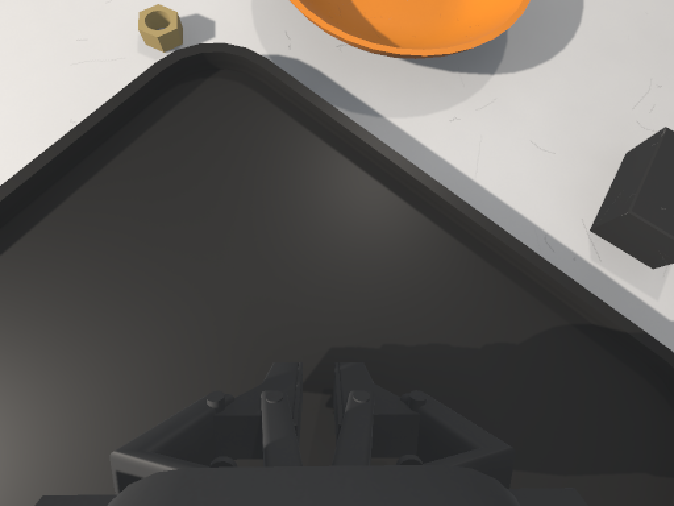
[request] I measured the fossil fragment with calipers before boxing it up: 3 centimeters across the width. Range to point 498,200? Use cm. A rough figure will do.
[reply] 16 centimeters
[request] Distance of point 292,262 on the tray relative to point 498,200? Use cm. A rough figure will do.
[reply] 9 centimeters
